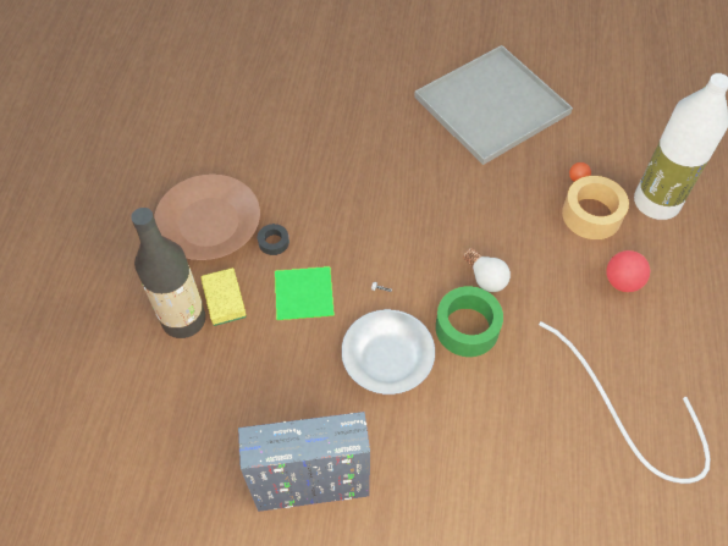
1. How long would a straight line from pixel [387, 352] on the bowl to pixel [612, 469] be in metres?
0.398
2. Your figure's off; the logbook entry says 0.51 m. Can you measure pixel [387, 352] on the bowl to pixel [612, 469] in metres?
0.51
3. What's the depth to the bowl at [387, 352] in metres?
1.707
